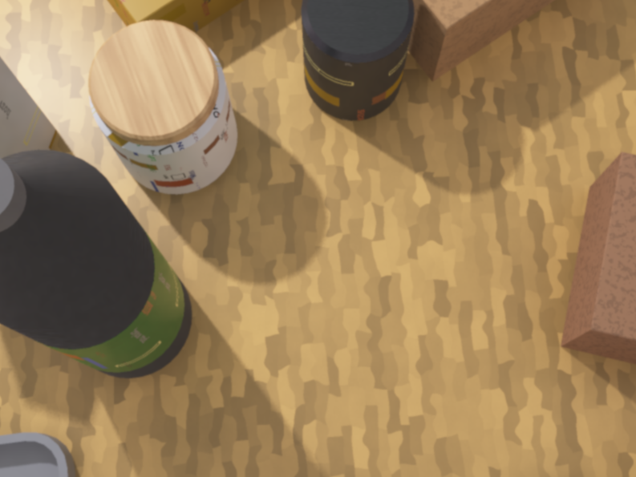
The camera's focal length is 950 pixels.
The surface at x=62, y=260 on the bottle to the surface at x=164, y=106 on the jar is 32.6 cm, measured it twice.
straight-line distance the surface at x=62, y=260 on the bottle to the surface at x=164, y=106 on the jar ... 32.6 cm.
